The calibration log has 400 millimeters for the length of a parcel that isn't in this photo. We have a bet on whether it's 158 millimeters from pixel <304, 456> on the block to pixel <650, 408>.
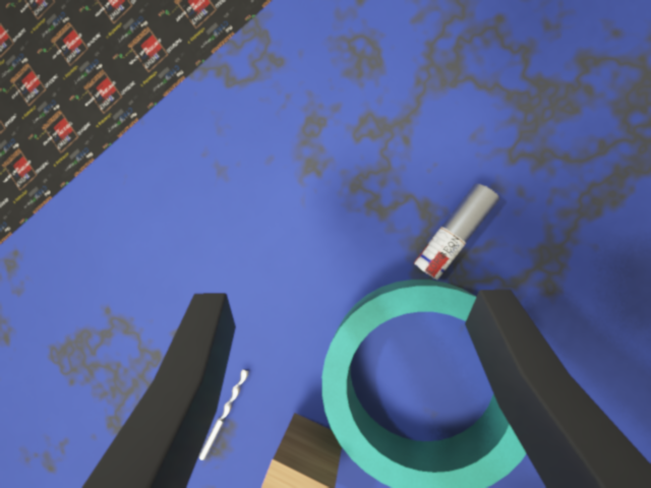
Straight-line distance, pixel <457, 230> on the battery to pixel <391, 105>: 75 millimeters.
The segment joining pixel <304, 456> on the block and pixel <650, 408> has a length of 170 millimeters.
